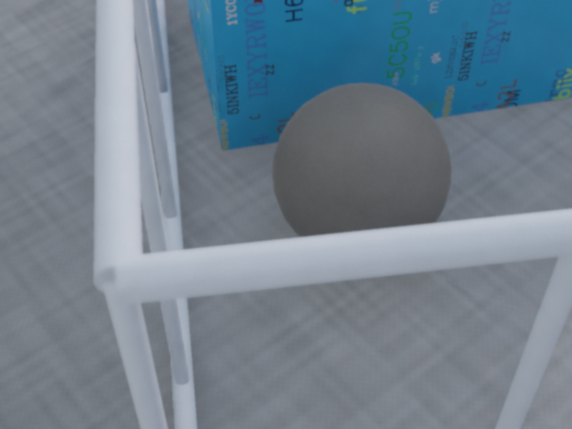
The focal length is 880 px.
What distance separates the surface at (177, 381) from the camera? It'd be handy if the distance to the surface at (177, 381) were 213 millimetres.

It's roughly 191 millimetres from the lens.

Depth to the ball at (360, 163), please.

The camera is 191 millimetres from the ball at (360, 163).

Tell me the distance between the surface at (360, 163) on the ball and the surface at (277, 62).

My estimate is 50 millimetres.

